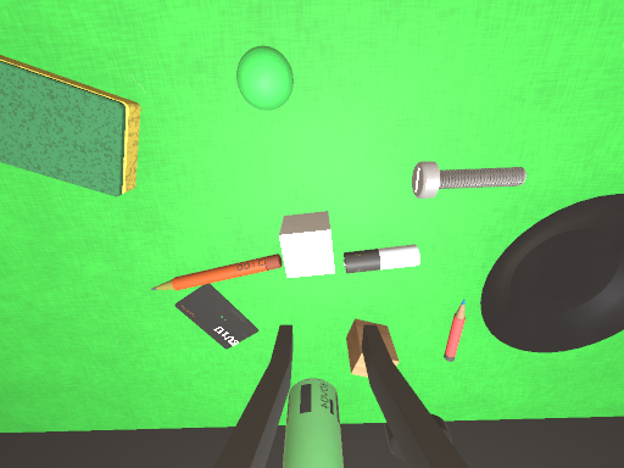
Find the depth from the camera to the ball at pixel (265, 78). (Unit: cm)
roughly 17.7 centimeters
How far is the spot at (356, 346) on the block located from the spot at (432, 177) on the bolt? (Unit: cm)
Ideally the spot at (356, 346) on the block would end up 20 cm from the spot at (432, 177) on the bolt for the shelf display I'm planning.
roughly 18.6 centimeters
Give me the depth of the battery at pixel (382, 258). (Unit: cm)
roughly 25.8 centimeters
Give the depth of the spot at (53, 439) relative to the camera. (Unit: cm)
roughly 59 centimeters
